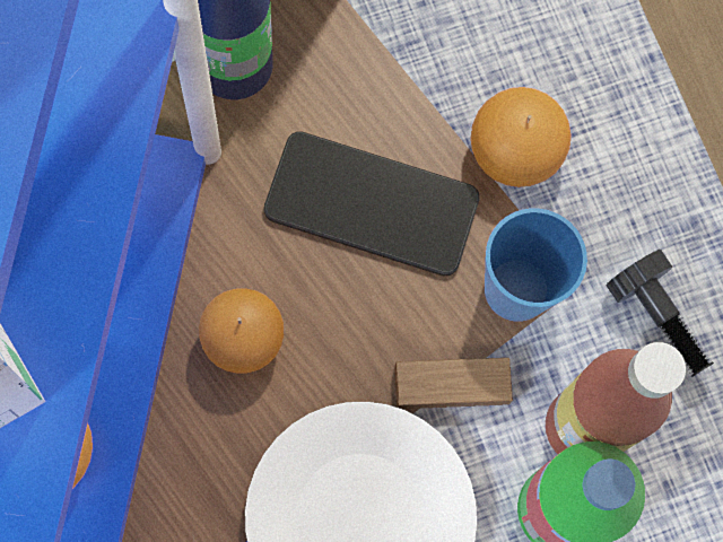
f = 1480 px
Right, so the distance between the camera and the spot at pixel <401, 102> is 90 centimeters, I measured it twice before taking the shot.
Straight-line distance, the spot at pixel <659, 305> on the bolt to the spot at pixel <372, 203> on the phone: 18 centimeters.
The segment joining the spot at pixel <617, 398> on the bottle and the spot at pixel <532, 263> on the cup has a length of 17 centimeters.
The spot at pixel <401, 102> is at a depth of 90 centimeters.
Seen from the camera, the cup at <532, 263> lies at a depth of 87 centimeters.
